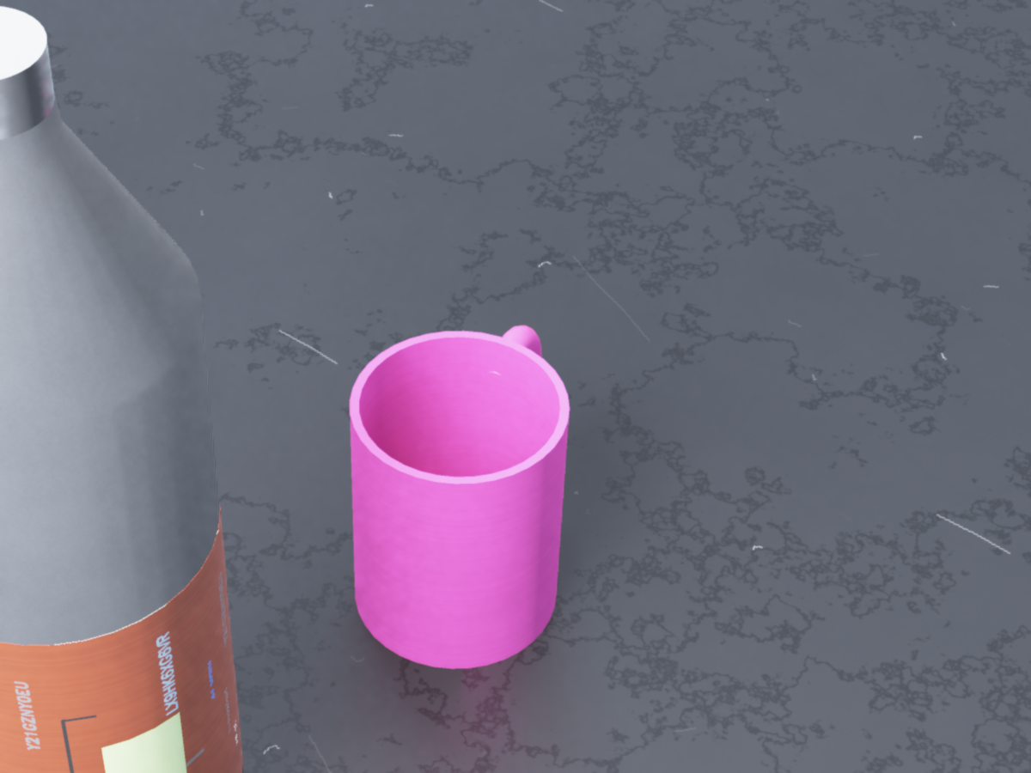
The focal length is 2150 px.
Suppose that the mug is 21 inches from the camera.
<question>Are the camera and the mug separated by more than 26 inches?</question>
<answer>No.</answer>
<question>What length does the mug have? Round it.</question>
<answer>About 3 inches.</answer>
